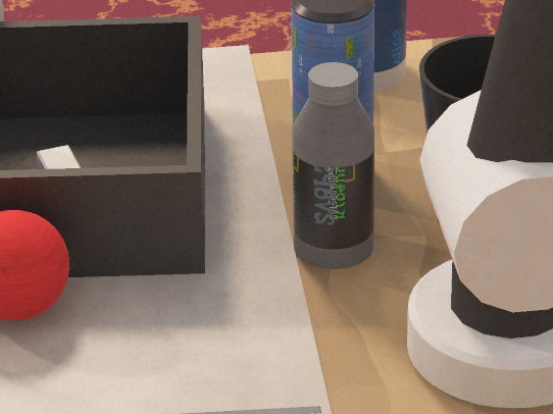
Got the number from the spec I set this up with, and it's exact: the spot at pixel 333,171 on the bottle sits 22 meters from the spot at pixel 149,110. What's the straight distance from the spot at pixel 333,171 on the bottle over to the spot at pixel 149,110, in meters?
It looks closer to 0.23 meters, so I'd double-check that 22 meters.

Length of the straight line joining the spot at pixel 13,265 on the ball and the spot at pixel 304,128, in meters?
0.19 meters

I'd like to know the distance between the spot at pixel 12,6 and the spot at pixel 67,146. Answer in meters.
1.71 meters

